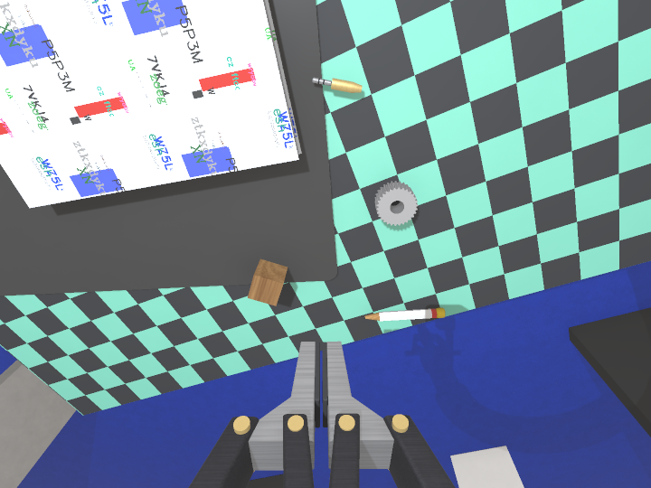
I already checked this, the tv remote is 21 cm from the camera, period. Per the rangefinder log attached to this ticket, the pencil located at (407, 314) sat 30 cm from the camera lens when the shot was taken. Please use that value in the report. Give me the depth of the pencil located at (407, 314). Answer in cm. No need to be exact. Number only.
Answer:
30
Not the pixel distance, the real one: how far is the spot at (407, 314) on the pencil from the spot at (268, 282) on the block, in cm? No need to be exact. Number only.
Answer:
13
